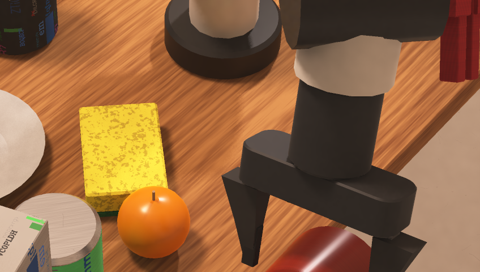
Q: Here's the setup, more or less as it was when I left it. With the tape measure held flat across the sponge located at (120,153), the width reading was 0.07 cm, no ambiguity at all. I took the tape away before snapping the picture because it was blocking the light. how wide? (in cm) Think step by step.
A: 0.07 cm can't be right, so I'll go by the picture.
Depth ≈ 123.8 cm
Edges: (83, 162), (163, 156)
Size in the image = sqrt((163 - 83)^2 + (162 - 156)^2) = 80 px
Focal length ≈ 1400 px
Real size = depth * size in the image / focal length = 123.8 * 80 / 1400 = 7.1 cm
